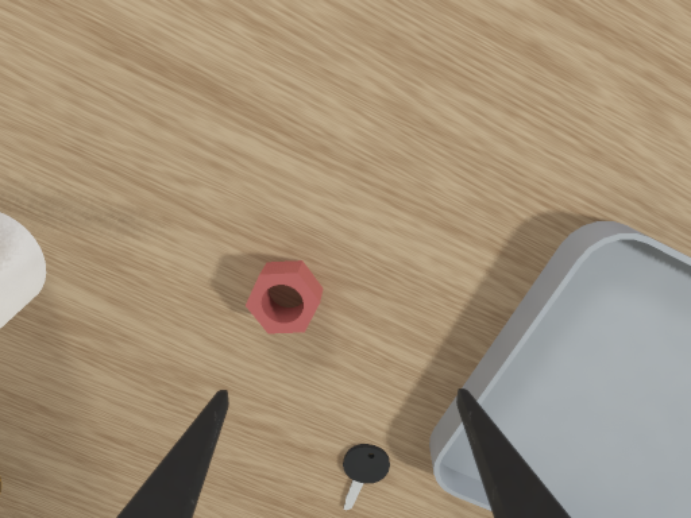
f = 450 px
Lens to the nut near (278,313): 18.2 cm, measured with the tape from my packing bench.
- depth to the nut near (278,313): 18.2 cm.
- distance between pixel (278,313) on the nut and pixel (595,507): 17.9 cm.
